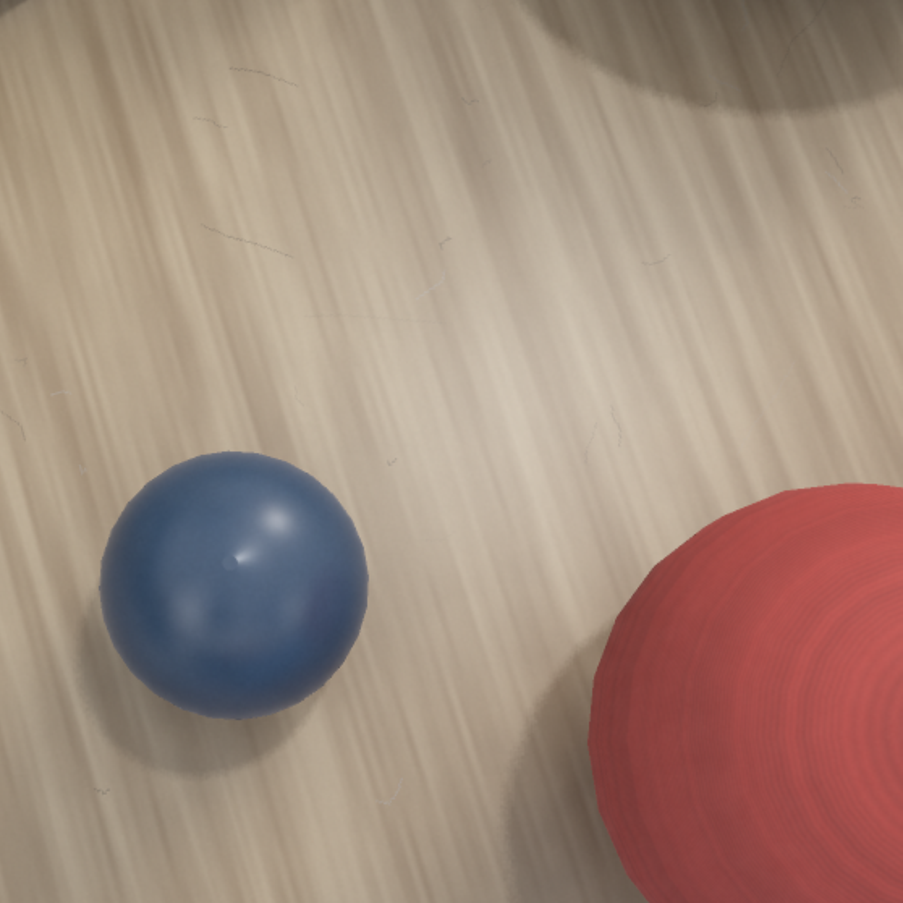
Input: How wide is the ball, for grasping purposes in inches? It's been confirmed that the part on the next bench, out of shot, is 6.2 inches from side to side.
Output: 1.6 inches
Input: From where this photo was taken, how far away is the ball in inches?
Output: 7.6 inches
